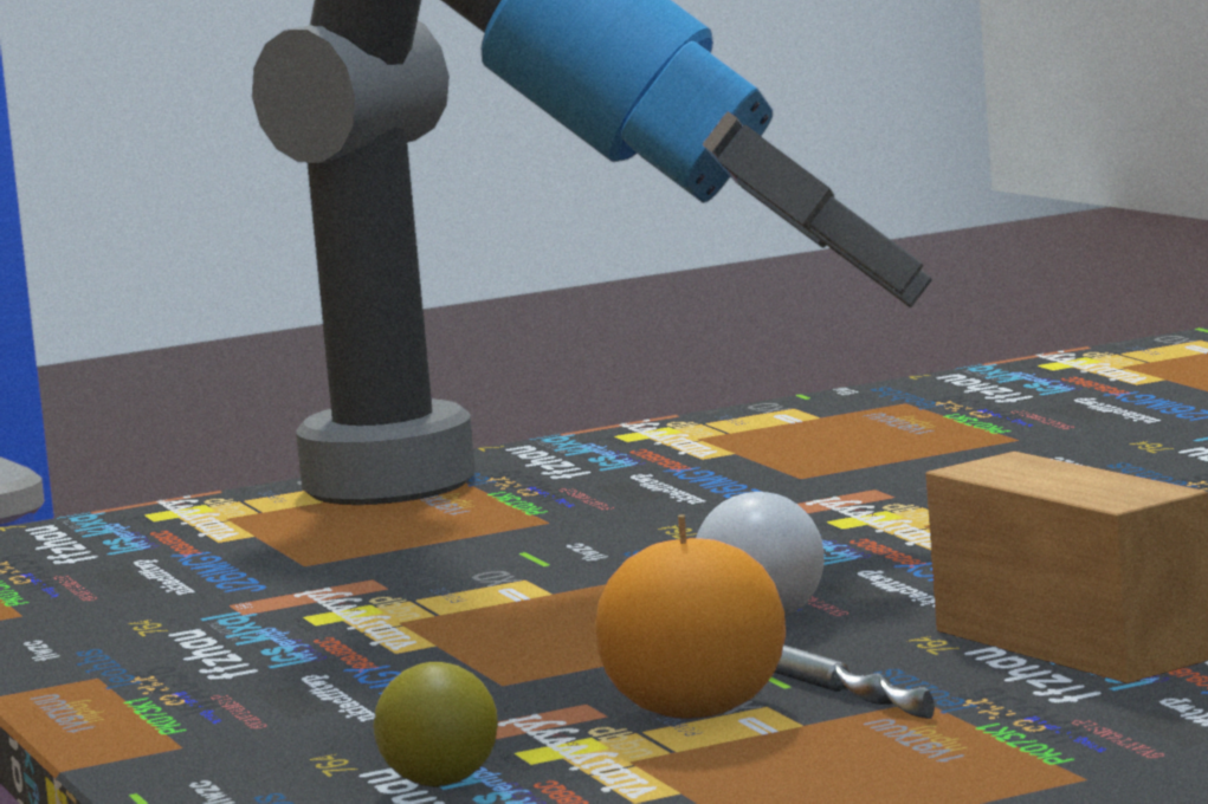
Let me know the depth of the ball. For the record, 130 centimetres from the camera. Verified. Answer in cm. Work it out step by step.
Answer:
Depth = 130.0 cm (given)
So the depth is 130.0 cm.
